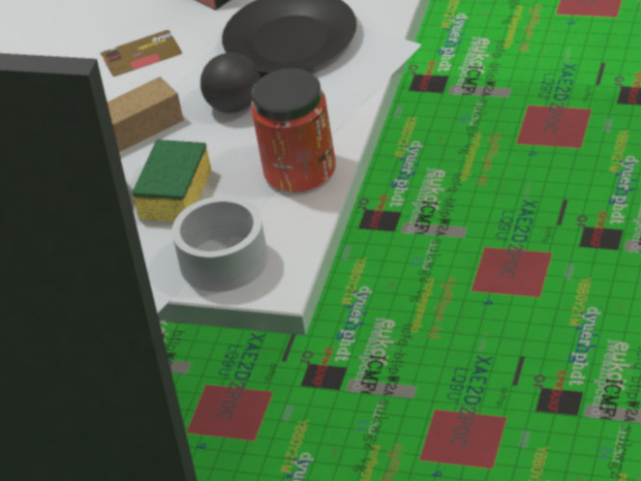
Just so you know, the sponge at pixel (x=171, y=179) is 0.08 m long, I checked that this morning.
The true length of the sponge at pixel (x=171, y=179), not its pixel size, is 0.08 m.
